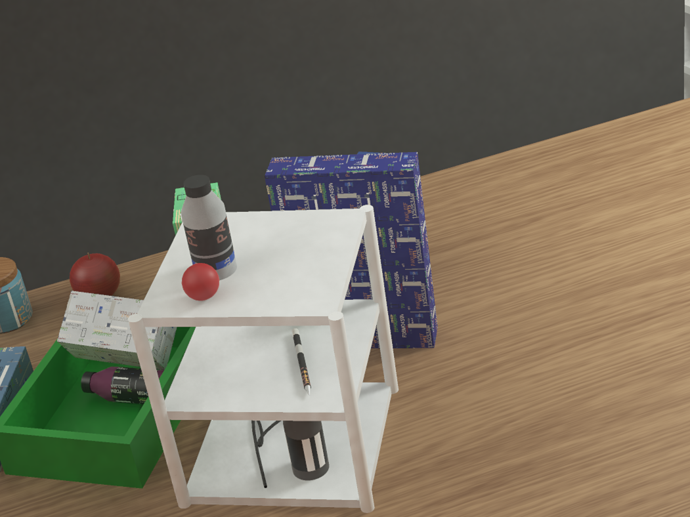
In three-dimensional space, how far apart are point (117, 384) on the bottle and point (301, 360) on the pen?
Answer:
~0.33 m.
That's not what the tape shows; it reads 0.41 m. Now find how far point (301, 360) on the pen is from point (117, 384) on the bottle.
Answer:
0.41 m.
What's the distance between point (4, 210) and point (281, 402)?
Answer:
~1.23 m.
